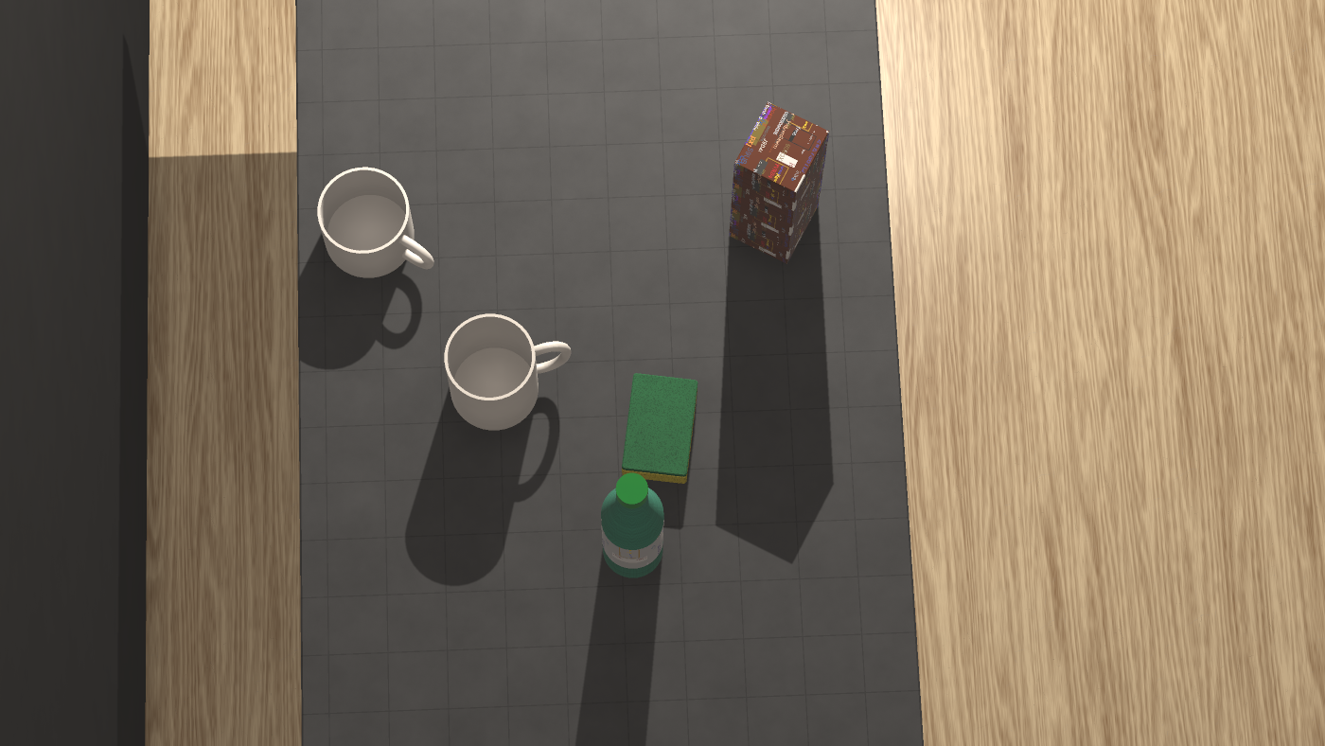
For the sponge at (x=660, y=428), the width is 0.06 m.
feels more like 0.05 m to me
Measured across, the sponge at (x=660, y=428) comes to 0.06 m.
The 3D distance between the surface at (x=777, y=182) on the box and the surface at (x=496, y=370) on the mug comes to 0.37 m.
